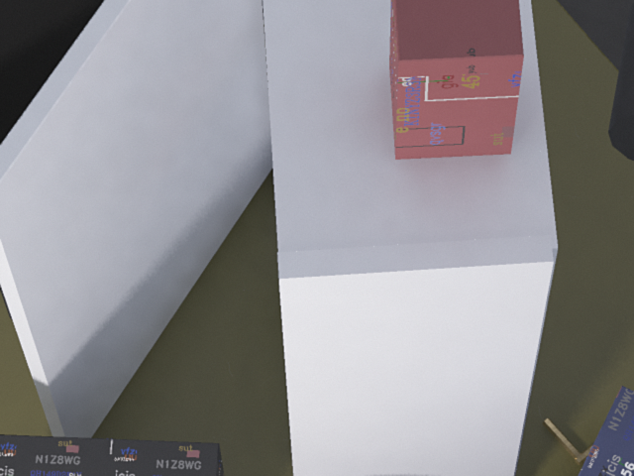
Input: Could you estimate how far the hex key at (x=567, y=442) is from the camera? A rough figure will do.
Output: 2 m
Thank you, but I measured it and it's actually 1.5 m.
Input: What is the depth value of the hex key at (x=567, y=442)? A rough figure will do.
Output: 1.5 m
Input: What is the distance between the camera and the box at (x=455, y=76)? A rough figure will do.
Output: 1.1 m
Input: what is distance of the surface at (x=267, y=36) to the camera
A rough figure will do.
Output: 1.2 m
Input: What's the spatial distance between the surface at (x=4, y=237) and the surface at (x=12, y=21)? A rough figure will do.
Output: 0.5 m
